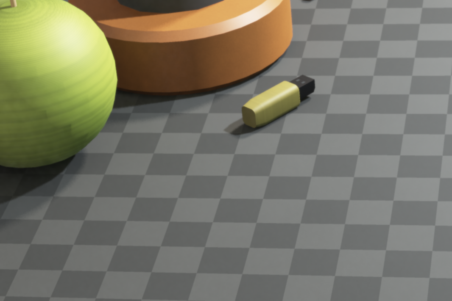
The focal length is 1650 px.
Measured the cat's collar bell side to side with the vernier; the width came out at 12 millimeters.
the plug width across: 13 millimeters
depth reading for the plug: 769 millimeters
